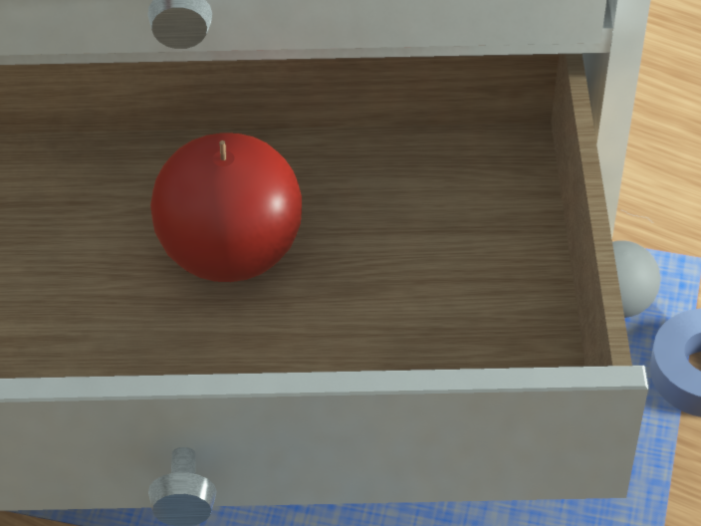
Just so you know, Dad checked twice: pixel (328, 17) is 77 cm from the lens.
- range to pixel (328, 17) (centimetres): 77
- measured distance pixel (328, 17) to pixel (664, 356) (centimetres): 33
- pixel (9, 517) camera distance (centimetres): 96.1
